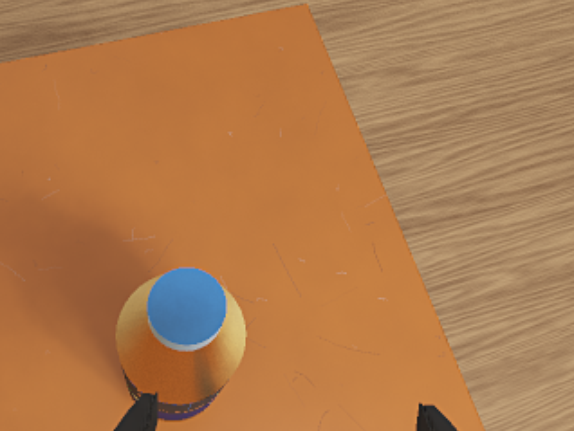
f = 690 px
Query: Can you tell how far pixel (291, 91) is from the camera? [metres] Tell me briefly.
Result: Pixel (291, 91) sits about 0.512 m away.
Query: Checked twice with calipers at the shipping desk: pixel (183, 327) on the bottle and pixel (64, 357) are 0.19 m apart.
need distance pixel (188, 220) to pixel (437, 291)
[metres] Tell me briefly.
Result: Straight line: 0.738 m.
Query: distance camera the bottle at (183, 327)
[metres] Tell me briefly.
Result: 0.249 m.
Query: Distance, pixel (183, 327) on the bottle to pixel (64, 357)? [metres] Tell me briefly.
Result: Straight line: 0.19 m.
